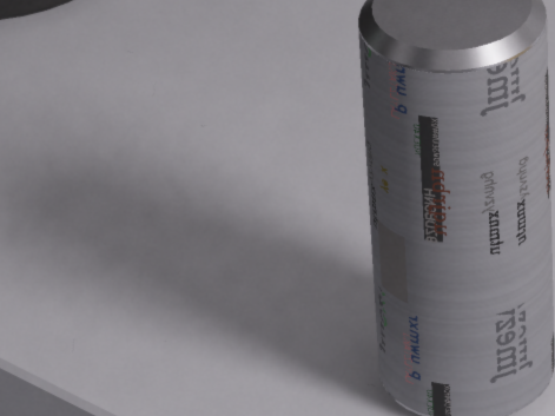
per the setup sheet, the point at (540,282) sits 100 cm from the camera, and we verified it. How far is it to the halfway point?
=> 50 cm.
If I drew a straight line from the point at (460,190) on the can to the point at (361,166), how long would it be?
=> 16.5 cm.
